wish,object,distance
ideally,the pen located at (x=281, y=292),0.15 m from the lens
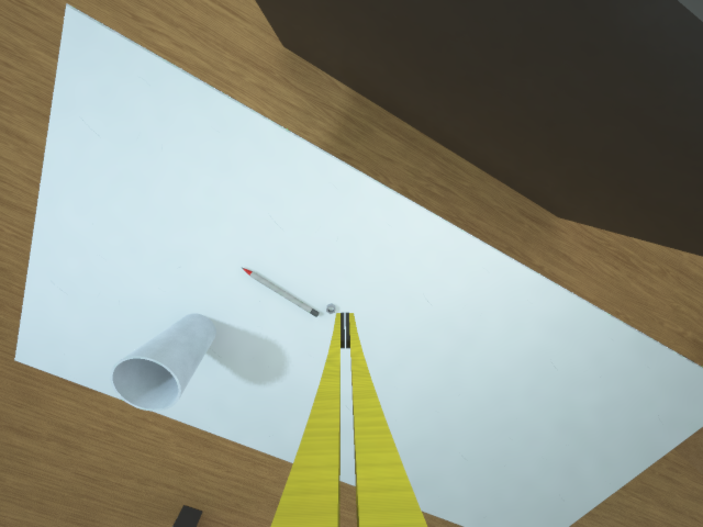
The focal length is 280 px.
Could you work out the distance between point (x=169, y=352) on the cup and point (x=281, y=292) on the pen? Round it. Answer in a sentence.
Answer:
My estimate is 0.15 m.
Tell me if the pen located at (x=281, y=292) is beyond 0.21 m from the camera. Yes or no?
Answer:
yes
